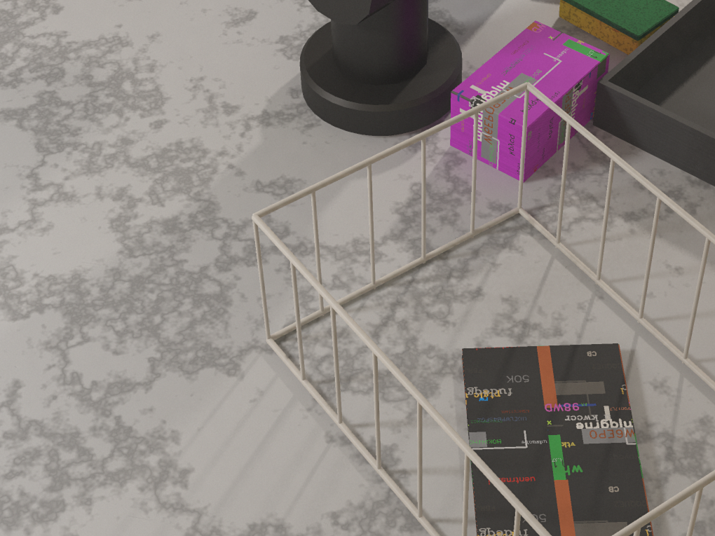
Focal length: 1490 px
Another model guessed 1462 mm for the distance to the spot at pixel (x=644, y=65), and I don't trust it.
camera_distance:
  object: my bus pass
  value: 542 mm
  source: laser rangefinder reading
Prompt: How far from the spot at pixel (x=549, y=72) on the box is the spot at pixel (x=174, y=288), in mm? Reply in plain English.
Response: Estimated: 361 mm.

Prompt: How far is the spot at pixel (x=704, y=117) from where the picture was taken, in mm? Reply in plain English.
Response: Somewhere near 1288 mm.

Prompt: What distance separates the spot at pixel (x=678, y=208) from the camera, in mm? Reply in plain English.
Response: 1023 mm.

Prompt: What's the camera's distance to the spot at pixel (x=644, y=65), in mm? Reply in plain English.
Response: Approximately 1299 mm.

